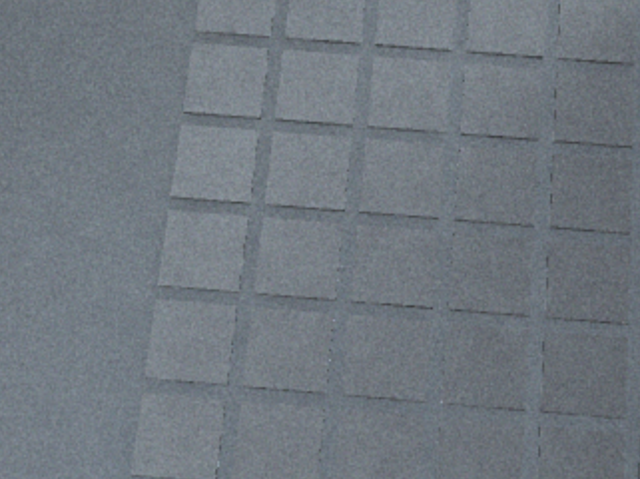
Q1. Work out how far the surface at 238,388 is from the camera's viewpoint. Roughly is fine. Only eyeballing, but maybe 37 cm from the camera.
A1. 28 cm

